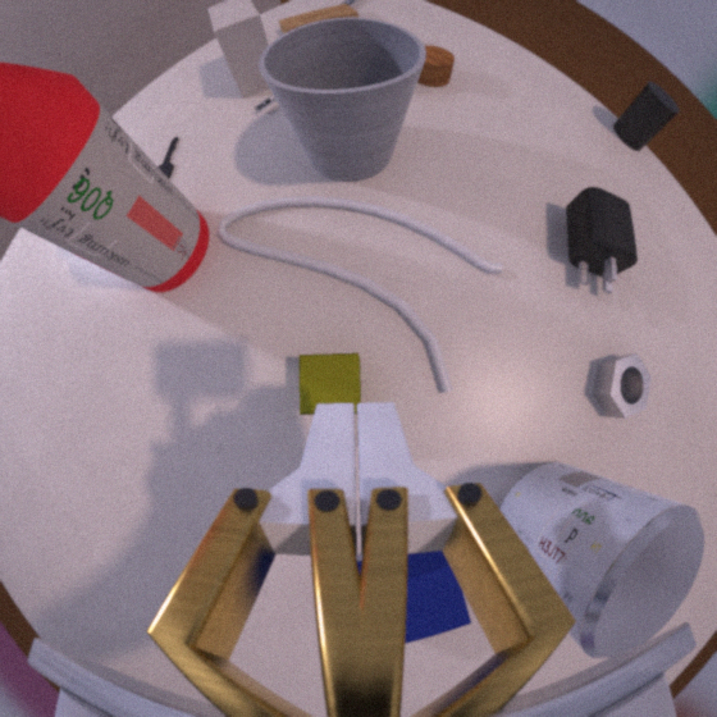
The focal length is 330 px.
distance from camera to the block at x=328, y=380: 15.8 cm
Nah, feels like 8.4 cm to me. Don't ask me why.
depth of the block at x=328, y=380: 15.8 cm
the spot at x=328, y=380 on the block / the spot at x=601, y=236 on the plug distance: 18.3 cm
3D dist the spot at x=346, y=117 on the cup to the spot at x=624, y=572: 22.2 cm
